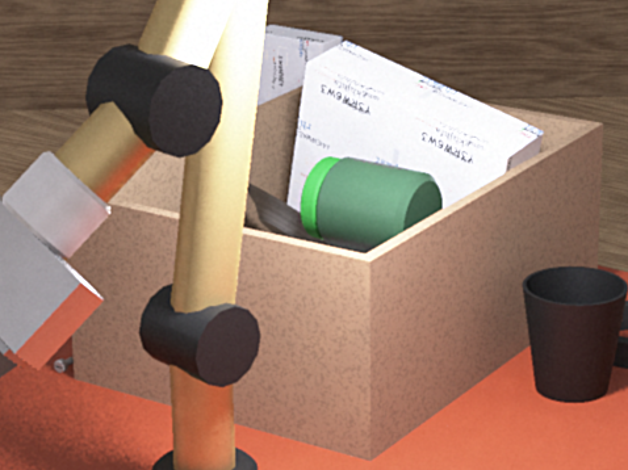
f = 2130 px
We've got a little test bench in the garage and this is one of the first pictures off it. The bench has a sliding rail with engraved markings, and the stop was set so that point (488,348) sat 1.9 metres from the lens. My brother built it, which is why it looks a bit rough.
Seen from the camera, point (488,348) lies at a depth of 1.9 metres.
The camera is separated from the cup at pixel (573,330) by 1.82 metres.
